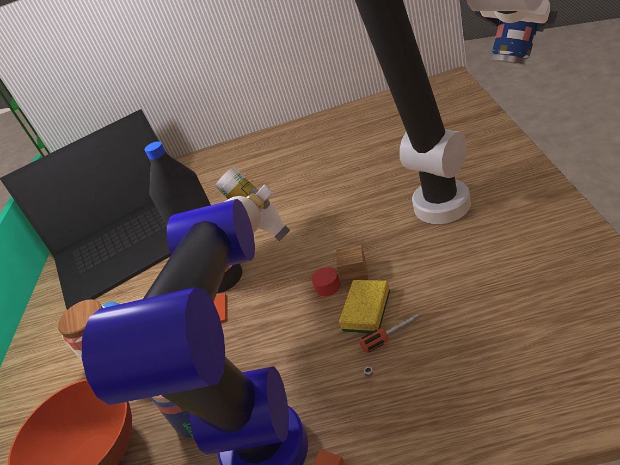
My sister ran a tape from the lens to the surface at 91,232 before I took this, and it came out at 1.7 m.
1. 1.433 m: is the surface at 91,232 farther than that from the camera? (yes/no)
Yes.
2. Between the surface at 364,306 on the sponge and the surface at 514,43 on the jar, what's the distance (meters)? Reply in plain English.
The surface at 364,306 on the sponge and the surface at 514,43 on the jar are 0.772 m apart.
